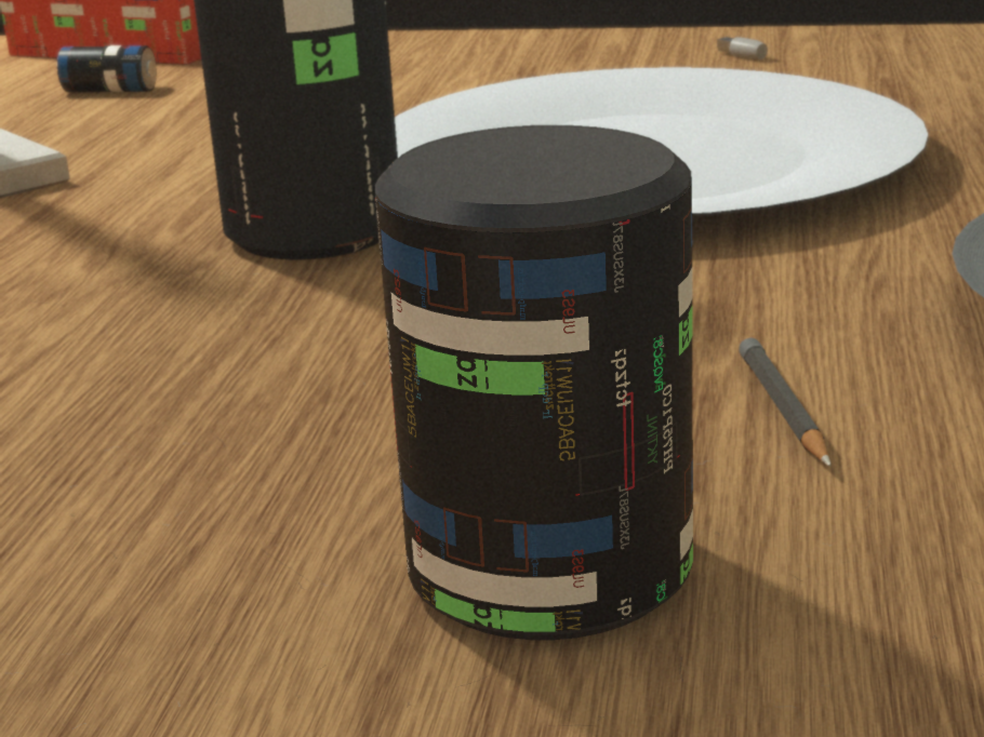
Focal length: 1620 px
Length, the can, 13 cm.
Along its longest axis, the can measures 13 cm.
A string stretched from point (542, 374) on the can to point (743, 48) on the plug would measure 65.5 cm.
